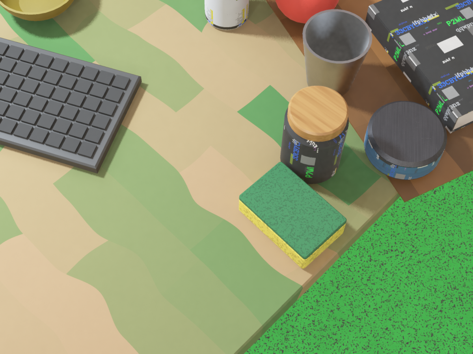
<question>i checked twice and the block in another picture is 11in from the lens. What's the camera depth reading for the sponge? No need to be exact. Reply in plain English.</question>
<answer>32in.</answer>
